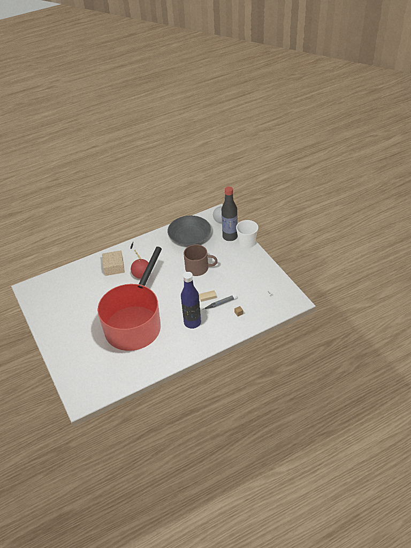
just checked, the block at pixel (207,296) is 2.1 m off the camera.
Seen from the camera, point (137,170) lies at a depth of 3.9 m.
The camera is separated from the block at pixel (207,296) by 2.1 m.
